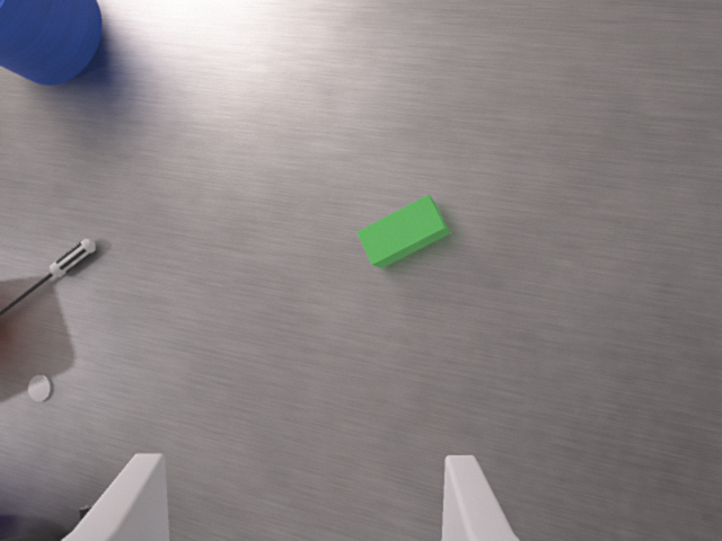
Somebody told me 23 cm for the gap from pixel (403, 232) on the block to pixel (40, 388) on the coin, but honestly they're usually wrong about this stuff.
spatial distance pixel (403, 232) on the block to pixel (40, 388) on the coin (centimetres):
31
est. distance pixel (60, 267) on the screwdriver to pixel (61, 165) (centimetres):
8
